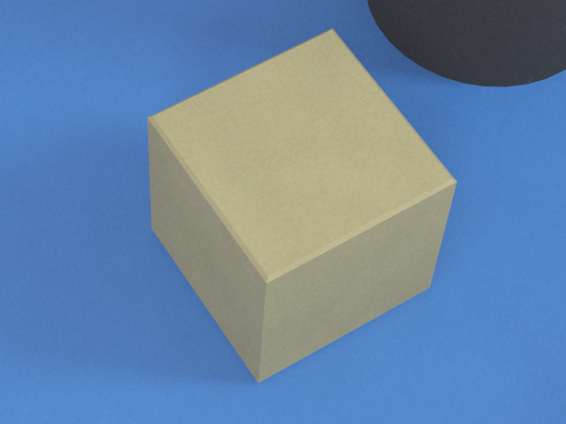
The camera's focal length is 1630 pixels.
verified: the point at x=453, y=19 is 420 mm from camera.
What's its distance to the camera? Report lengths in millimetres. 420 mm
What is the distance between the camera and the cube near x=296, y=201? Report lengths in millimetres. 358 mm
